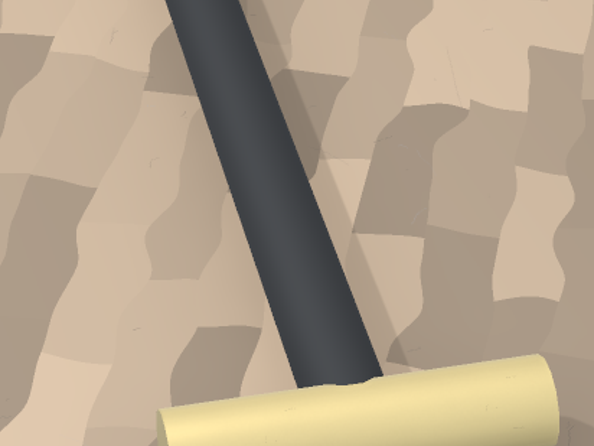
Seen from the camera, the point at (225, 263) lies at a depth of 0.782 m.
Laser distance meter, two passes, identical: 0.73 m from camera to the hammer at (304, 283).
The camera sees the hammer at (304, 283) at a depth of 0.73 m.
